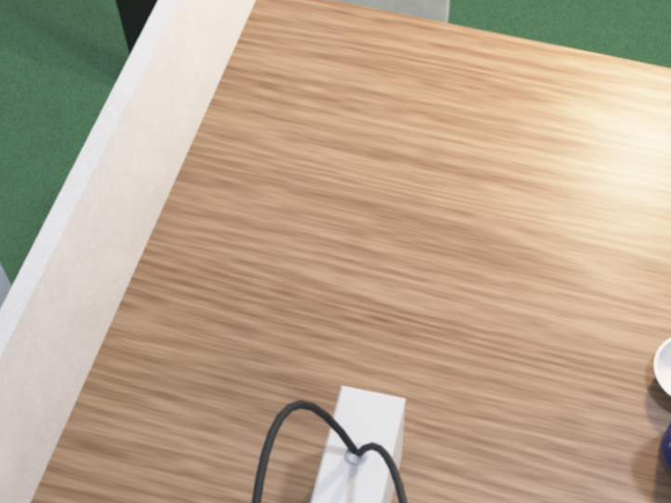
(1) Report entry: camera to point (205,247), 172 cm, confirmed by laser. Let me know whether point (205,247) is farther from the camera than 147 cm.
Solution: Yes.
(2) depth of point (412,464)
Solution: 152 cm.
